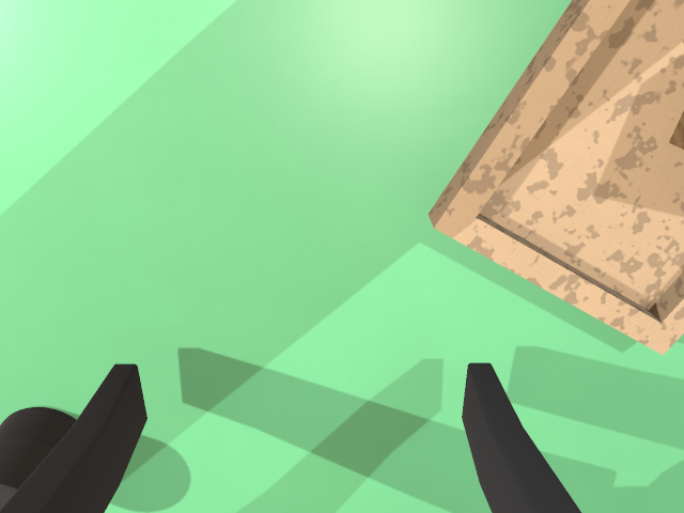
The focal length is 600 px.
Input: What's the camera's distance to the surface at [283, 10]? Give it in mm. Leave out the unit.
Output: 140
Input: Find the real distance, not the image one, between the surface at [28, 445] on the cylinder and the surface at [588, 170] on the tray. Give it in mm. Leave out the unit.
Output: 172
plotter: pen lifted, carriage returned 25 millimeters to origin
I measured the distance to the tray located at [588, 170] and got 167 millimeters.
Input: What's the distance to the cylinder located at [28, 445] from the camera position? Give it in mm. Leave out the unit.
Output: 185
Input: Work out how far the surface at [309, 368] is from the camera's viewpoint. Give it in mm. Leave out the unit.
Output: 197
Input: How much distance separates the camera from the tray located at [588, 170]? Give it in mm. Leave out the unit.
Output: 167
